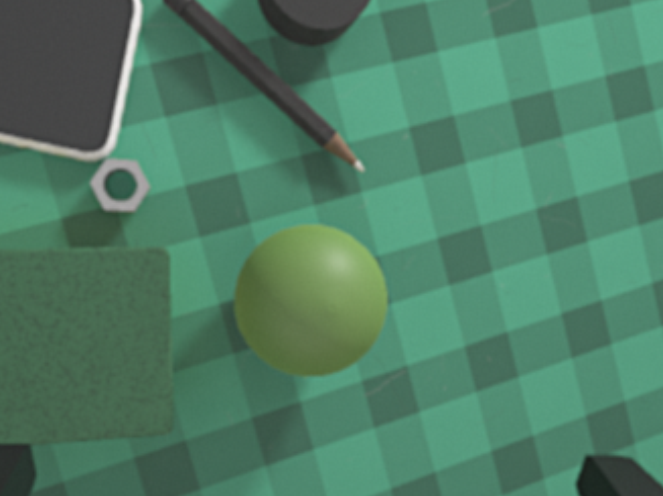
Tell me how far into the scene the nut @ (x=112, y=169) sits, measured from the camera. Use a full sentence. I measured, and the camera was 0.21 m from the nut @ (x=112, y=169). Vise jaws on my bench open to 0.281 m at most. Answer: The z-distance from the camera to the nut @ (x=112, y=169) is 0.21 m.
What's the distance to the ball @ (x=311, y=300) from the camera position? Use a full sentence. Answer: Relative to the camera, the ball @ (x=311, y=300) sits at a depth of 0.185 m.
